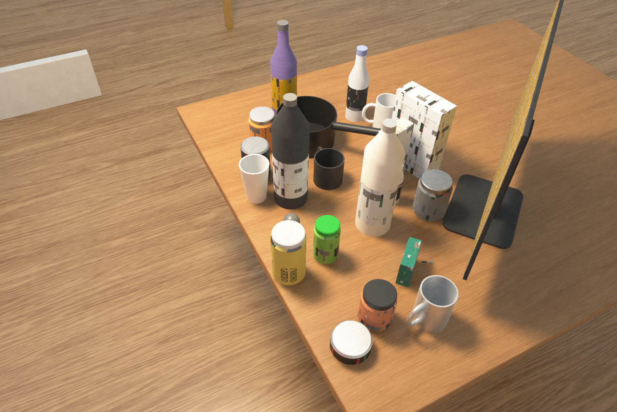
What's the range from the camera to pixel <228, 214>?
Approximately 2245mm.
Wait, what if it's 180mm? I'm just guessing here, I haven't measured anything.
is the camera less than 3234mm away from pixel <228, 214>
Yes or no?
Yes
